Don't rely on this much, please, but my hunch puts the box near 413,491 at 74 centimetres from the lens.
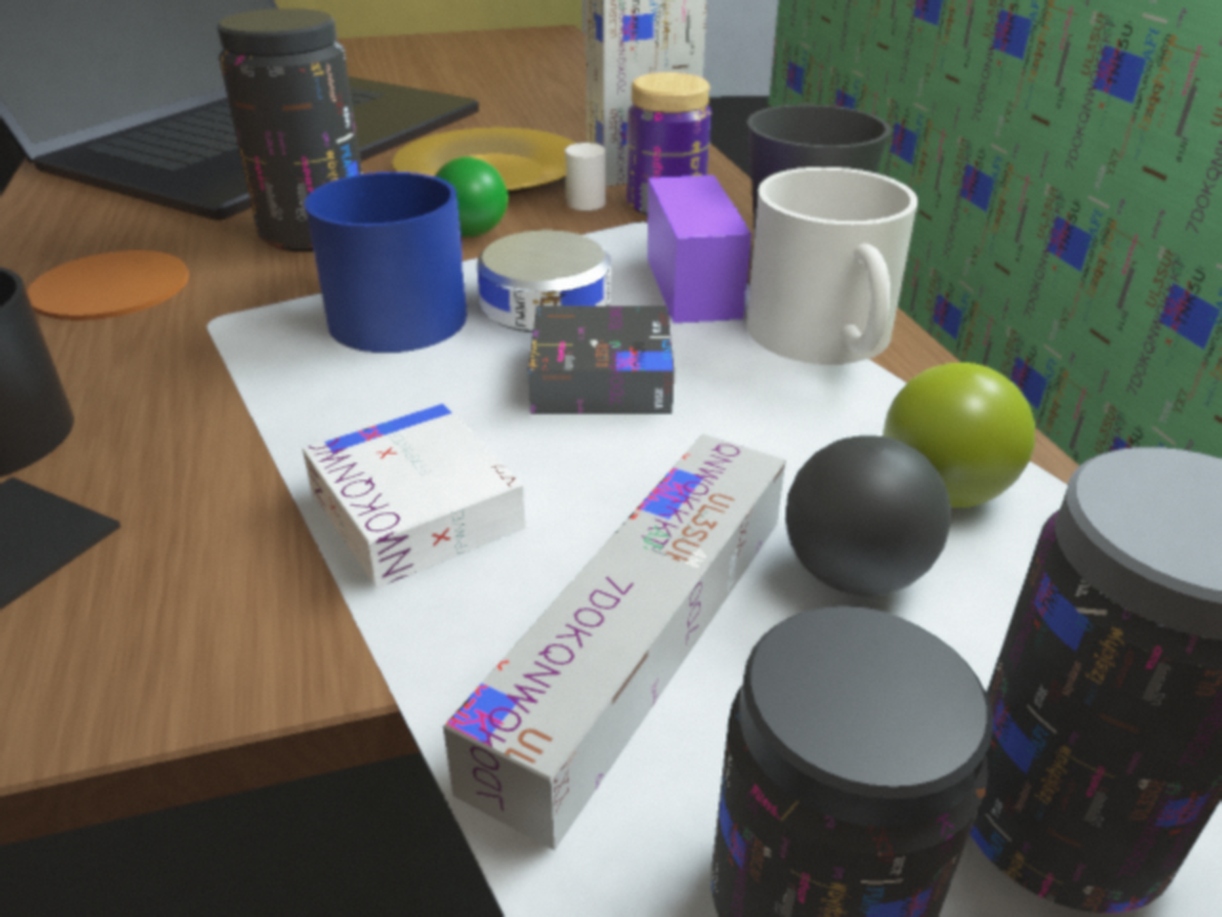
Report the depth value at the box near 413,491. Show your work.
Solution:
True span ≈ 7.7 cm
Edge pixels: (332, 521), (493, 456)
Apparent span = √((493 - 332)² + (521 - 456)²) = 174 px
Focal length ≈ 970 px
Distance from the camera = focal length · true span / apparent span = 970 · 7.7 / 174 = 42.9 cm
